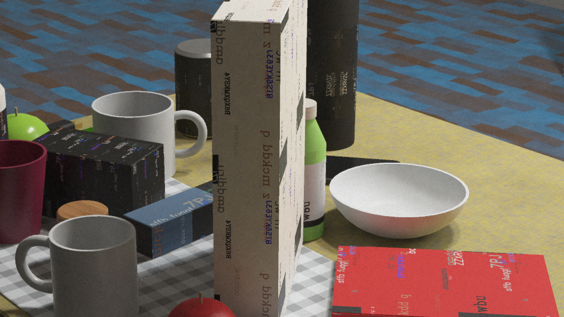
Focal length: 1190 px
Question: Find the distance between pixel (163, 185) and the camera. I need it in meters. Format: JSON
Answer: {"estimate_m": 1.245}

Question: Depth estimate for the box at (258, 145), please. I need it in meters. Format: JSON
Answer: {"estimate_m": 0.94}

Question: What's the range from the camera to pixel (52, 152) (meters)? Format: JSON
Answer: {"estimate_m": 1.205}

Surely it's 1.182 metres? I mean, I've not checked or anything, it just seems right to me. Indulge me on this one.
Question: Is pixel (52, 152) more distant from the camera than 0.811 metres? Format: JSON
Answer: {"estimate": true}

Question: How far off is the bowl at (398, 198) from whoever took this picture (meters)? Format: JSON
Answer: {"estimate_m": 1.269}

